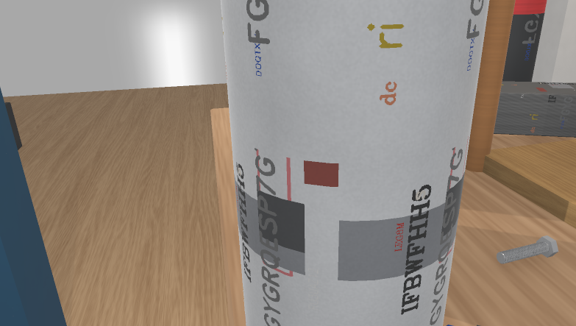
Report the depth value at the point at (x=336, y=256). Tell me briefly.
Estimated at 107 mm.
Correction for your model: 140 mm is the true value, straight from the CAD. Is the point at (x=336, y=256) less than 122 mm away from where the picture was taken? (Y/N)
N.
